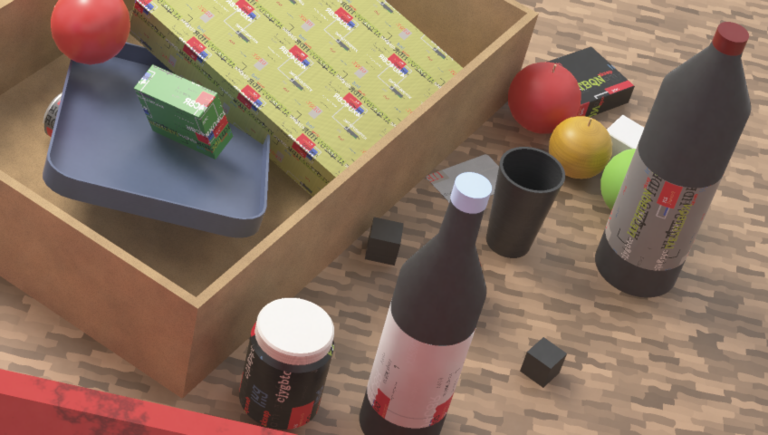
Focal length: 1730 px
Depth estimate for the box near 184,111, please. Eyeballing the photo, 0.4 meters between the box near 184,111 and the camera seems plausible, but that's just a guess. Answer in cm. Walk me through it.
Physical size ≈ 10.2 cm
Edges: (135, 89), (231, 133)
Size in pixels = √((231 − 135)² + (133 − 89)²) = 106 px
Depth = focal length × physical size ÷ size in pixels = 1730 × 10.2 ÷ 106 = 166.5 cm
